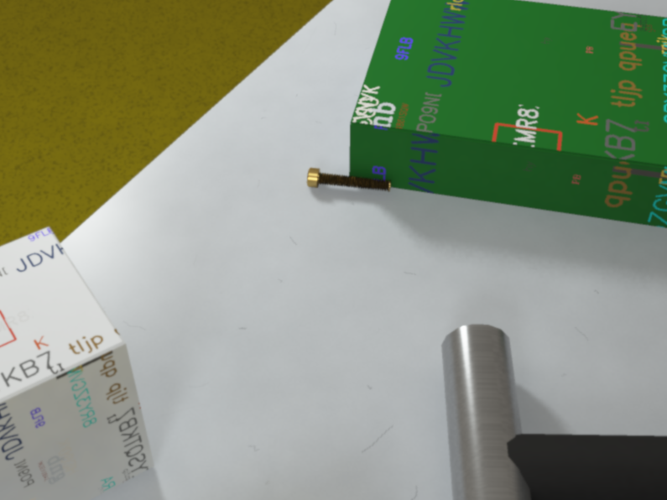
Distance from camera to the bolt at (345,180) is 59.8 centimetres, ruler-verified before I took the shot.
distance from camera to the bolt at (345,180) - 59.8 centimetres.
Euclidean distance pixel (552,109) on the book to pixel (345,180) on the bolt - 12.8 centimetres.
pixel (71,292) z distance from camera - 42.2 centimetres.
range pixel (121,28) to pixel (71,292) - 227.7 centimetres.
